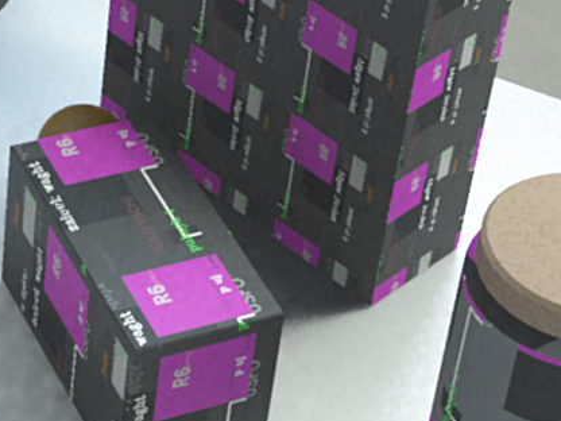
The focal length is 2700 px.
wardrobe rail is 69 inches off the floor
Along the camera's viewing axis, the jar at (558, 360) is 37 inches out.
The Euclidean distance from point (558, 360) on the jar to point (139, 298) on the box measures 6 inches.
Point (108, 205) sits 41 inches from the camera.
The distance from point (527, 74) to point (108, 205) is 70 inches.
